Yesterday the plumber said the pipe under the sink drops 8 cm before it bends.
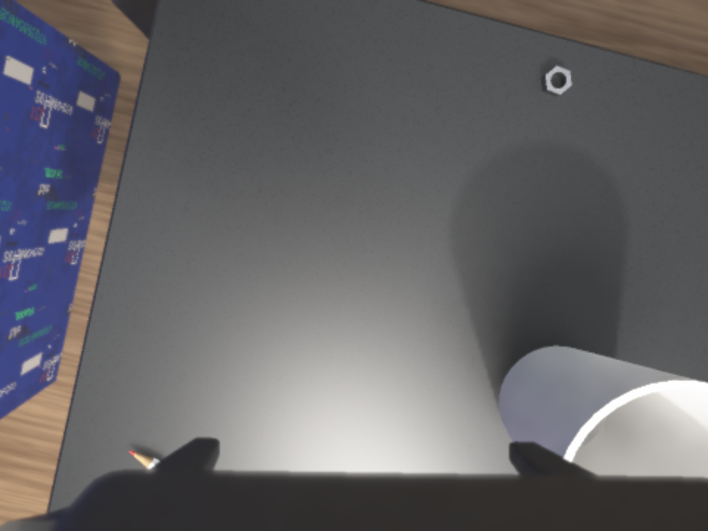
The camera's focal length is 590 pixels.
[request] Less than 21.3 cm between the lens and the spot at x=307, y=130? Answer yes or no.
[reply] No.
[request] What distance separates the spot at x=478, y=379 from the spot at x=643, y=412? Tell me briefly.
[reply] The distance is about 8.2 cm.
